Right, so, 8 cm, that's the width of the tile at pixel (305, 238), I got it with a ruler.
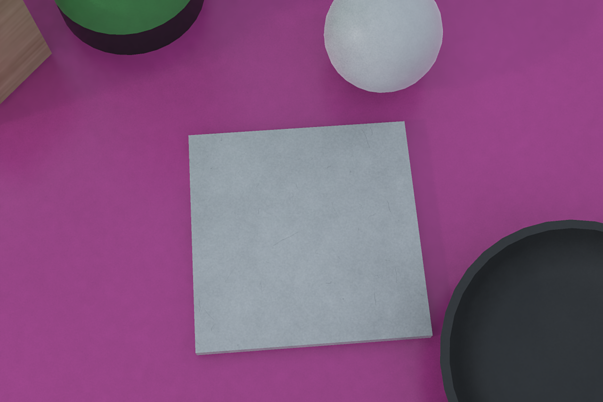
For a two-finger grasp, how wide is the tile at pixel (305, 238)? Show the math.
Real span ≈ 8.0 cm (given)
No estimate is needed, so the answer is 8.0 cm.
